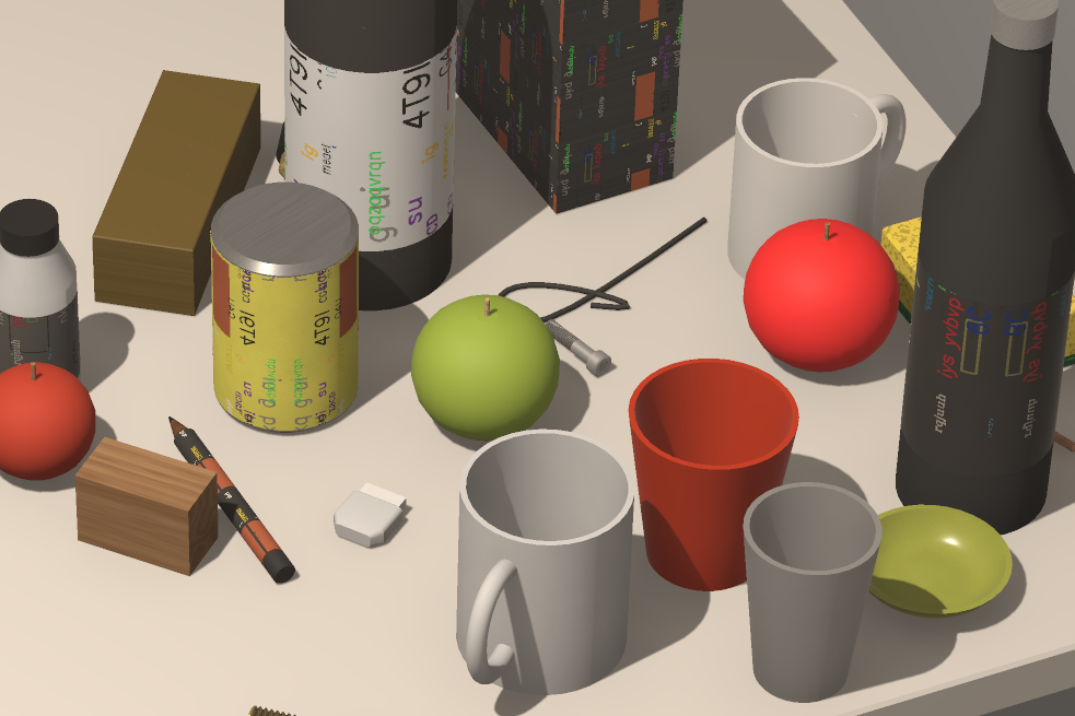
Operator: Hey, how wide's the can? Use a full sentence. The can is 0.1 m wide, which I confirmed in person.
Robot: The true width of the can is 0.1 m.
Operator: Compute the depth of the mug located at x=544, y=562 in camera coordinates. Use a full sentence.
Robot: The camera sees the mug located at x=544, y=562 at a depth of 3.24 m.
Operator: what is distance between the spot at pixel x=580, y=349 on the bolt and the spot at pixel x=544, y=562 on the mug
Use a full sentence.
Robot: Going straight from the spot at pixel x=580, y=349 on the bolt to the spot at pixel x=544, y=562 on the mug covers 0.36 m.
